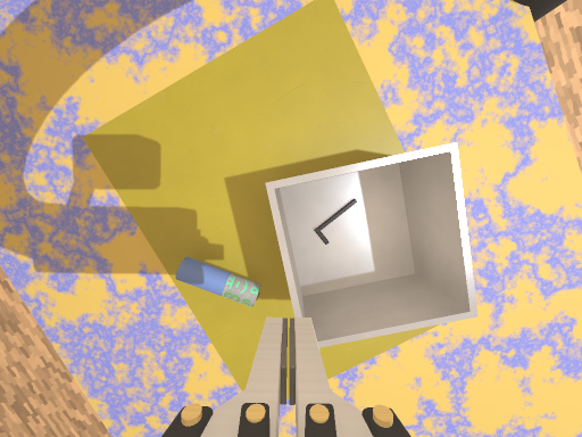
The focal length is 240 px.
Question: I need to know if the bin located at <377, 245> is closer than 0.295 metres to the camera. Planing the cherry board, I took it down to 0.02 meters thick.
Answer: yes

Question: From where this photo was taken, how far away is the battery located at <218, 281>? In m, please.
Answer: roughly 0.204 metres

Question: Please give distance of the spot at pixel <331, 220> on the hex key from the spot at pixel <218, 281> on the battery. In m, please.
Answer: roughly 0.109 metres

